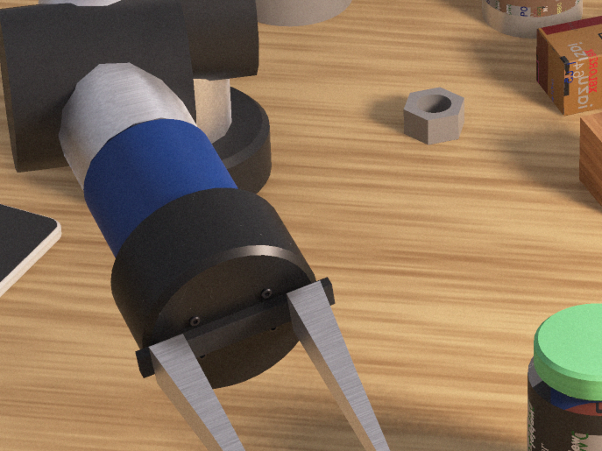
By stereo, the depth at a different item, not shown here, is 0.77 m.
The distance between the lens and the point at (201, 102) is 1.78 m.
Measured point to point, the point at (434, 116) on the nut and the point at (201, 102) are 0.15 m apart.
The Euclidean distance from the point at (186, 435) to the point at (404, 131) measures 0.3 m.
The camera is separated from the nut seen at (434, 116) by 1.84 m.
